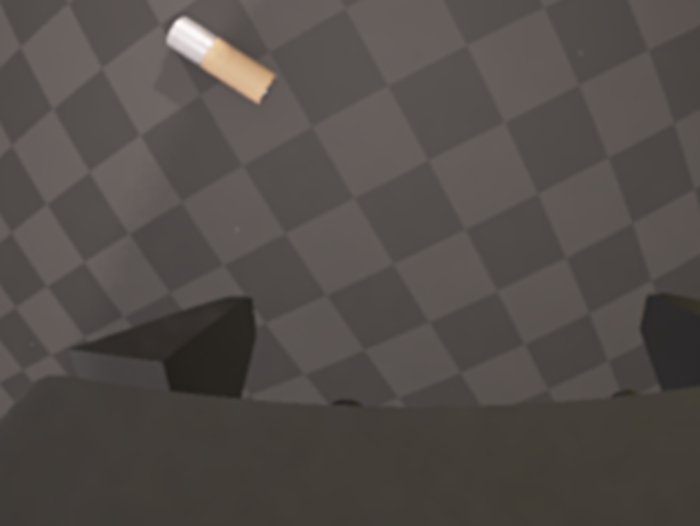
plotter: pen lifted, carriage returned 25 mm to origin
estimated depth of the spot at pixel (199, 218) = 257 mm
